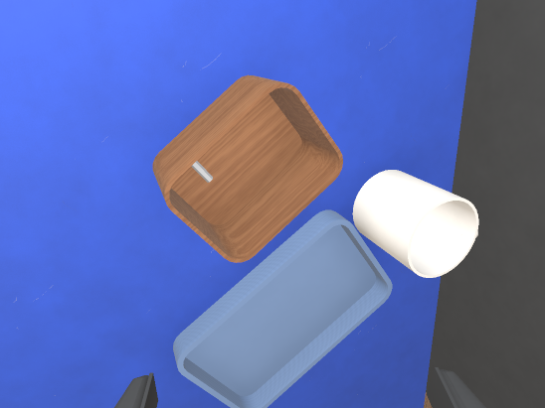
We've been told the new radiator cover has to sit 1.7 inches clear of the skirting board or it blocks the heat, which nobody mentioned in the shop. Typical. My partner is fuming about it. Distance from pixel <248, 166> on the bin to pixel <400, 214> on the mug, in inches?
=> 6.3 inches
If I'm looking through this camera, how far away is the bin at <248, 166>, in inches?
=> 15.5 inches
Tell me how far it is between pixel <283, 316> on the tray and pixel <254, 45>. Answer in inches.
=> 12.2 inches
